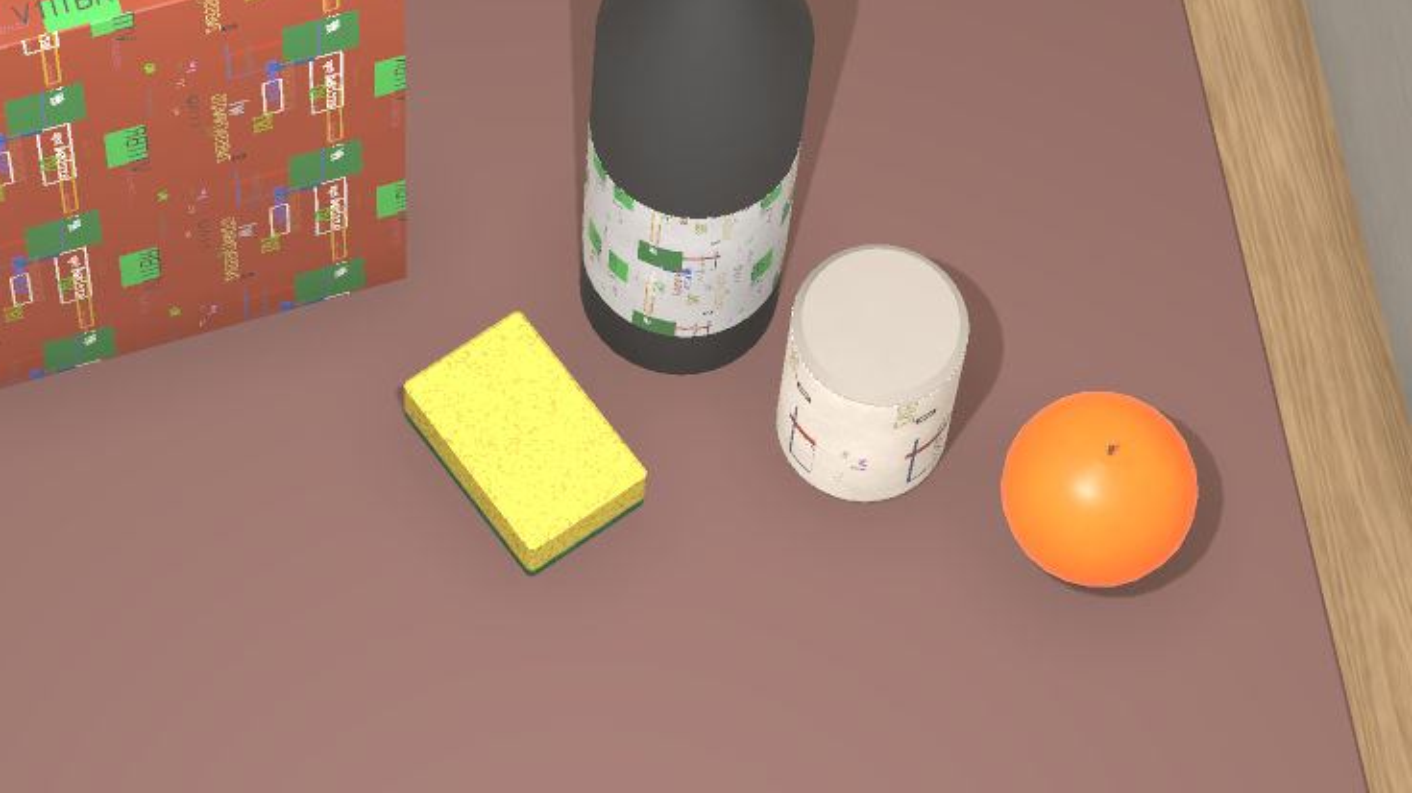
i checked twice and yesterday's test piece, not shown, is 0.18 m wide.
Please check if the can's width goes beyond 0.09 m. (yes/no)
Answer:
No
